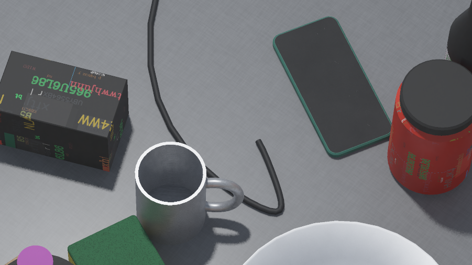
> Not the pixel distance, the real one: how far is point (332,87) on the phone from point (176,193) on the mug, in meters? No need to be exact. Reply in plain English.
0.2m or so.
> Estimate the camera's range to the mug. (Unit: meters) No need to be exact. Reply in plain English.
Depth: 2.5m.
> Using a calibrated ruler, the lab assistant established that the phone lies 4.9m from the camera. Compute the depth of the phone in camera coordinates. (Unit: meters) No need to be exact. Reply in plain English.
The camera is 4.9m from the phone.
